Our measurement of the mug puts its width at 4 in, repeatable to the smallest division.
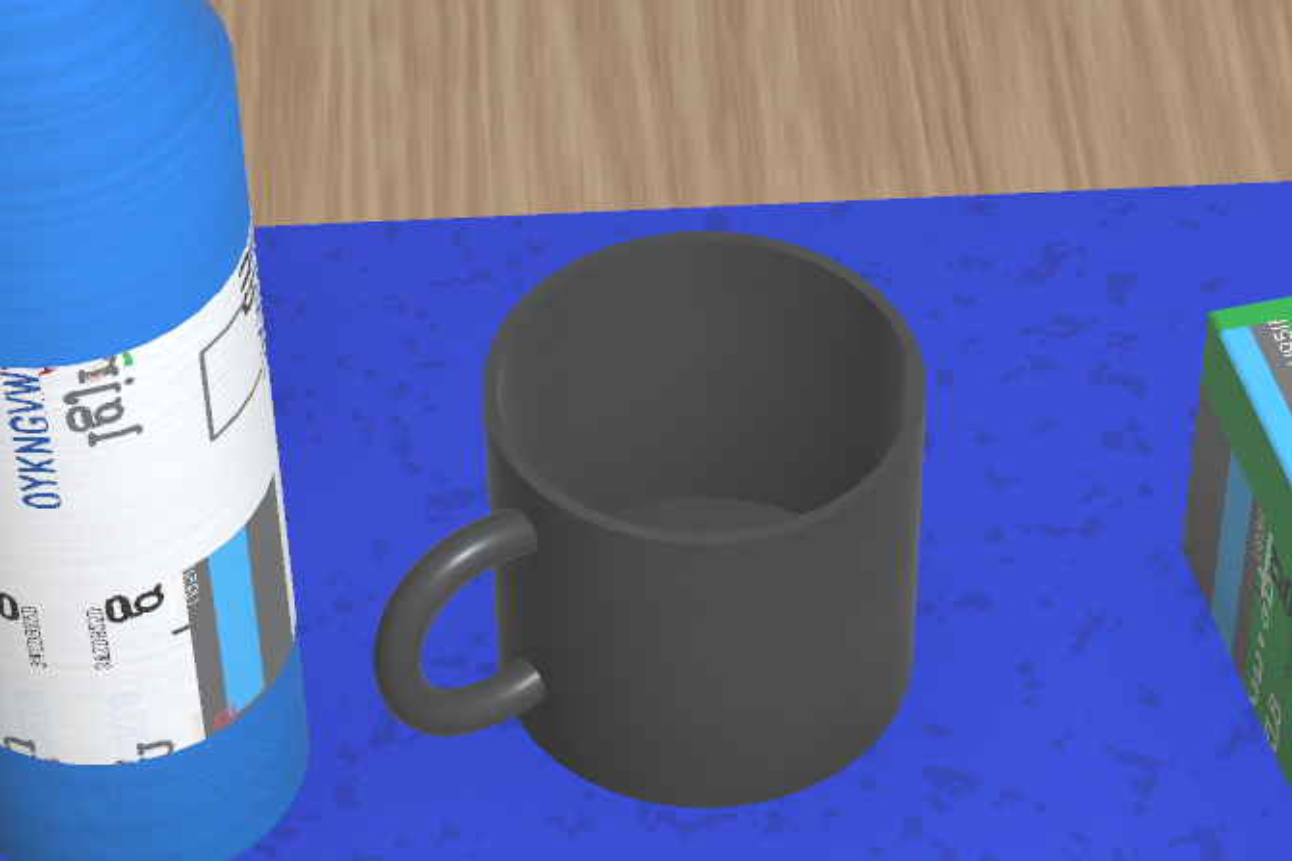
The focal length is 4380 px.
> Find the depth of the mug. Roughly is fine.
40 in
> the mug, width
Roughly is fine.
4 in
